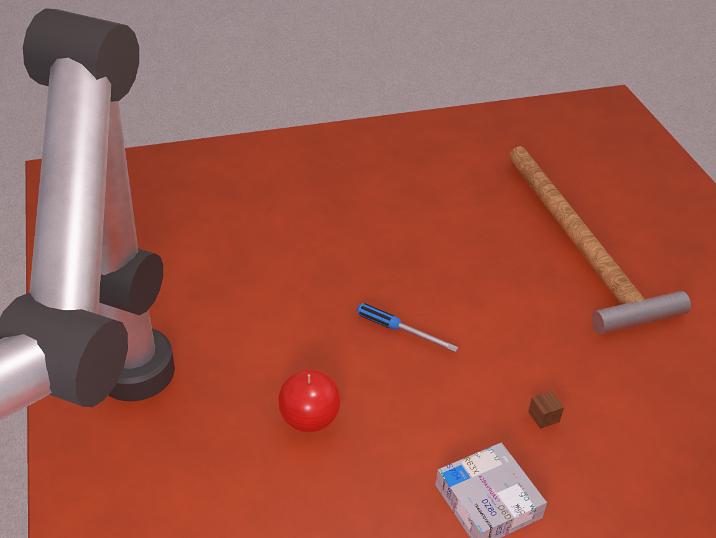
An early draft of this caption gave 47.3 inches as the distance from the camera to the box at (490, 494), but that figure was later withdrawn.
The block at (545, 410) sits 35.1 inches from the camera.
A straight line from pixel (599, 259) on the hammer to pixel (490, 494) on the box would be 14.3 inches long.
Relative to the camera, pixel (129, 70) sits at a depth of 28.1 inches.
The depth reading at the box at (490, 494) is 32.1 inches.
